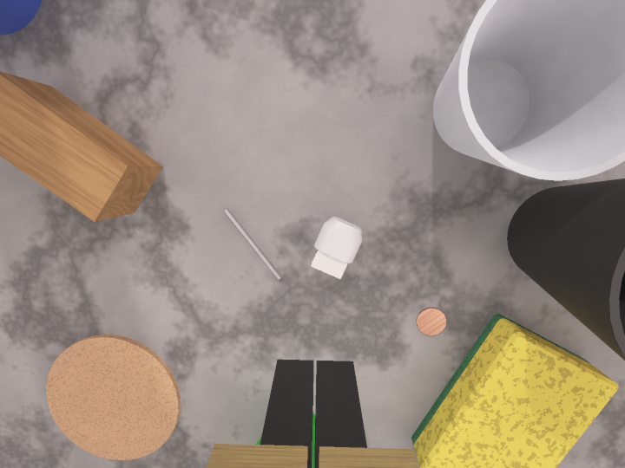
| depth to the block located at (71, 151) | 18.4 cm |
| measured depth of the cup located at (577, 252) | 14 cm |
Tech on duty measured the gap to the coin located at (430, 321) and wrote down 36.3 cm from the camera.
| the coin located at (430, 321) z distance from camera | 36.3 cm |
